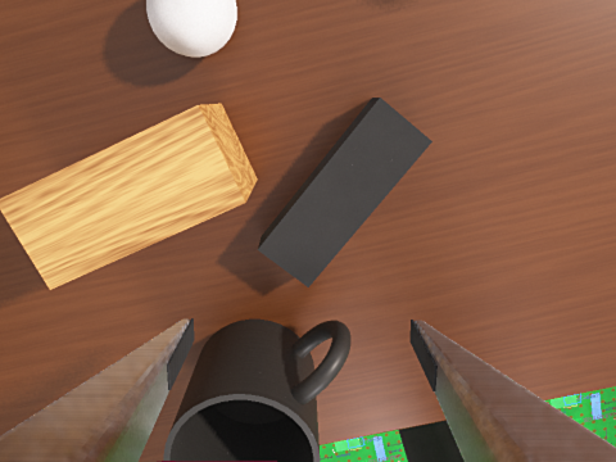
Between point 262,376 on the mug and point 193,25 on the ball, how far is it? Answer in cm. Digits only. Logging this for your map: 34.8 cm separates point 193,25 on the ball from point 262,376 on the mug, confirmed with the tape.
34.8
